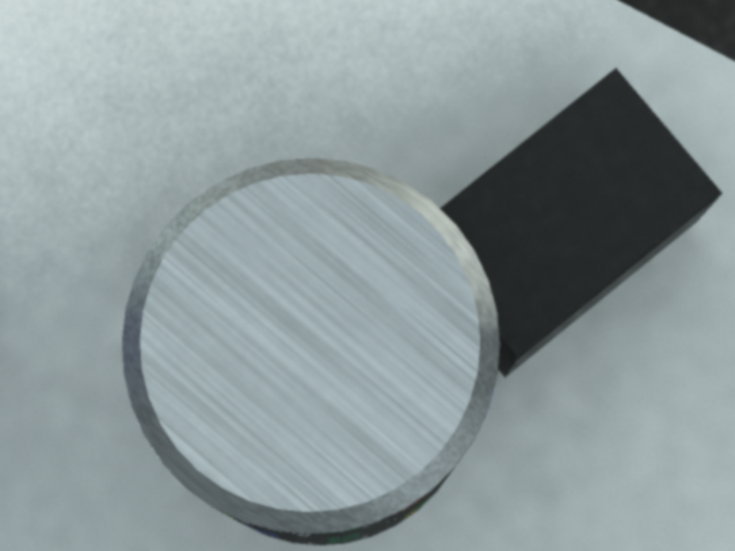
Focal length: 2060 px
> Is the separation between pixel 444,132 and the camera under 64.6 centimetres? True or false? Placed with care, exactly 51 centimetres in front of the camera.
True.
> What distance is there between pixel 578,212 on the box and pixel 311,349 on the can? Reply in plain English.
9.9 centimetres
